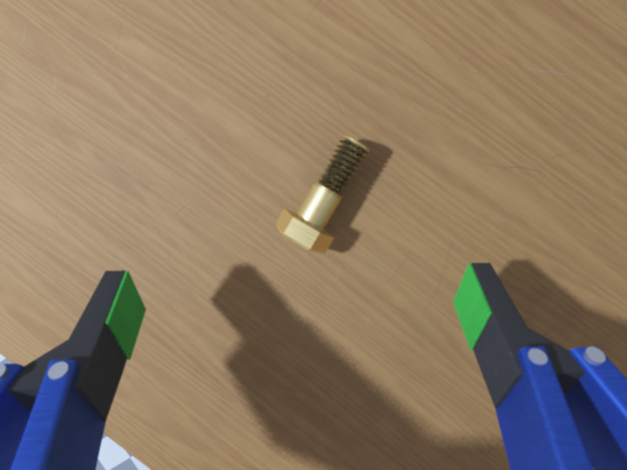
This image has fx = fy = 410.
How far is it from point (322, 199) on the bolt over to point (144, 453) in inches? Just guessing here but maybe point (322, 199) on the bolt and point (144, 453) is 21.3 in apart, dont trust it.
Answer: 5.4 in
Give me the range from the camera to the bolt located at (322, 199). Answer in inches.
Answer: 5.7 in
